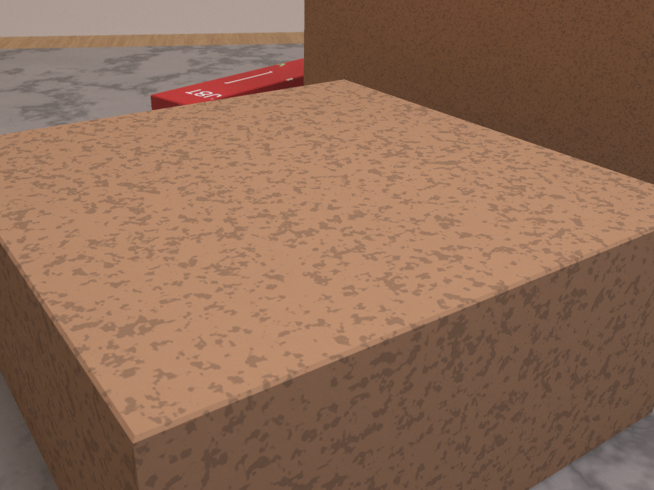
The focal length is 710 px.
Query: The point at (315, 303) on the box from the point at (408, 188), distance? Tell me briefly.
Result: 7.9 centimetres or so.
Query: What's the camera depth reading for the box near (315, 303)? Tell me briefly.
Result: It's 16.6 centimetres away.
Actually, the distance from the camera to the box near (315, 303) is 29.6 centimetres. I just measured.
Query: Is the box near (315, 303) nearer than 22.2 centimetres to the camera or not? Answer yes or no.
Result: no
